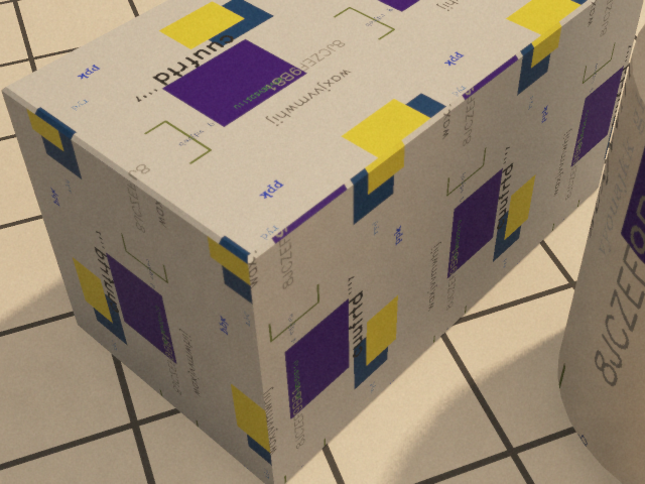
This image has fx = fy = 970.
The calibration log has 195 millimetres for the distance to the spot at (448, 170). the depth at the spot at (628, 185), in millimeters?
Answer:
165 millimetres from the camera.
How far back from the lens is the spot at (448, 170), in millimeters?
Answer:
195 millimetres, going by the figure you gave.
